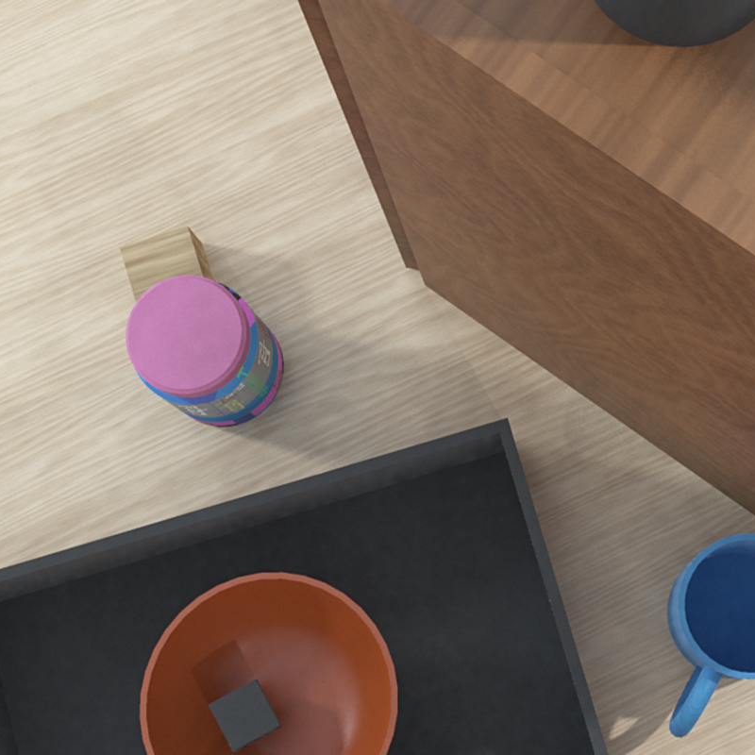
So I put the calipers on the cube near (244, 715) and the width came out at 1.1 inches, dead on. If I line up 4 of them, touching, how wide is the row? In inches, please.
That would be 4.4 inches.
